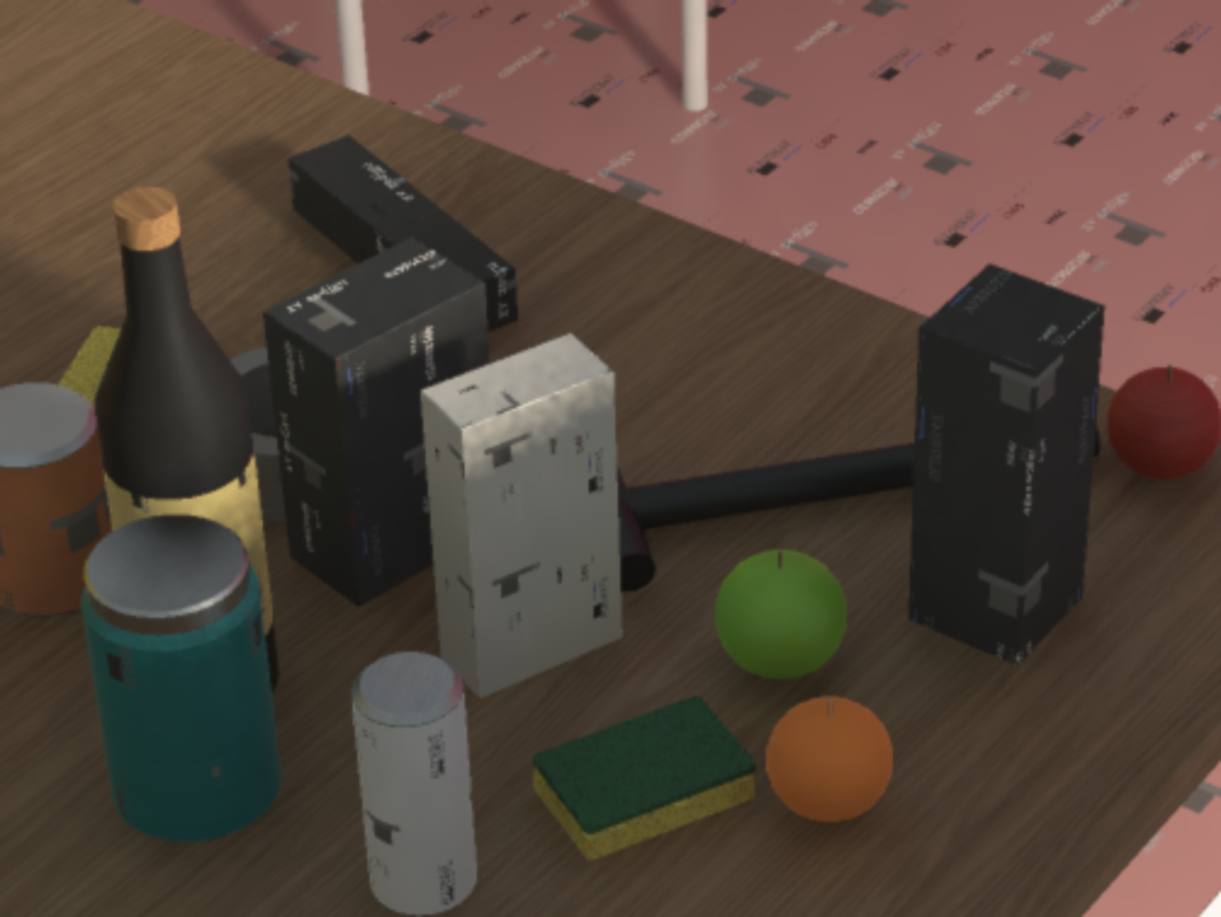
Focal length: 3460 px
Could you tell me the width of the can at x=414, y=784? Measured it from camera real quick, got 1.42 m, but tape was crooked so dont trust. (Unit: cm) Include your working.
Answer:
Depth ≈ 166.4 cm
Edges: (361, 788), (468, 780)
Apparent size = √((468 - 361)² + (788 - 780)²) = 107 px
Actual size = depth × apparent size / focal length = 166.4 × 107 / 3460 = 5.1 cm
